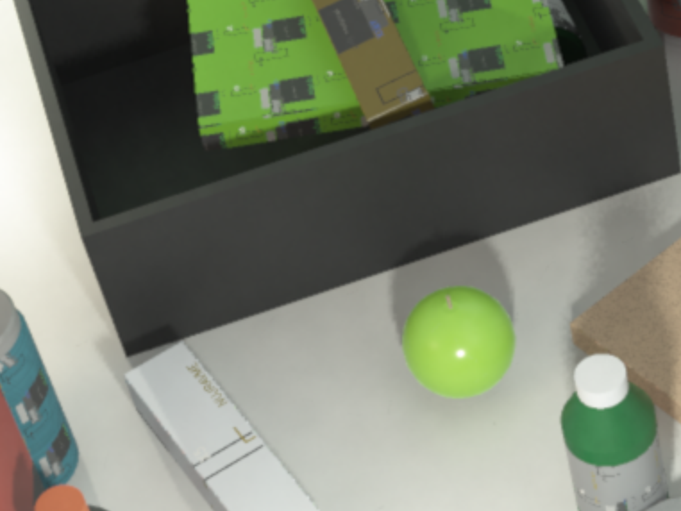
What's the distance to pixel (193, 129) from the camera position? 1.91 m
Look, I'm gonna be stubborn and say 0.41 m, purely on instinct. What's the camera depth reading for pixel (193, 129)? 1.91 m
